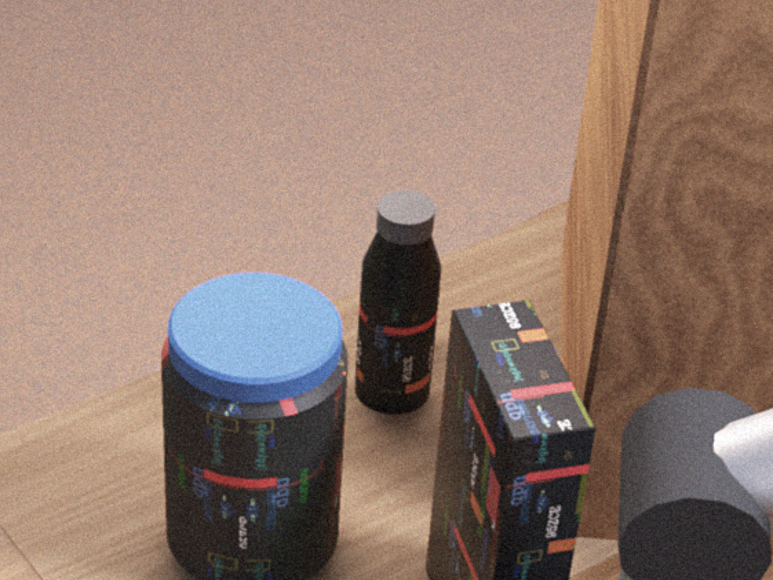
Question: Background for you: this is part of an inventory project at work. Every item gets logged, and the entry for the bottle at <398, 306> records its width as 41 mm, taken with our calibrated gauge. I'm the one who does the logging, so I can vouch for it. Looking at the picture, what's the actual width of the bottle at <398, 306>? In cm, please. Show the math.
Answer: Actual size ~ 4.1 cm (as stated)
Answer: 4.1 cm
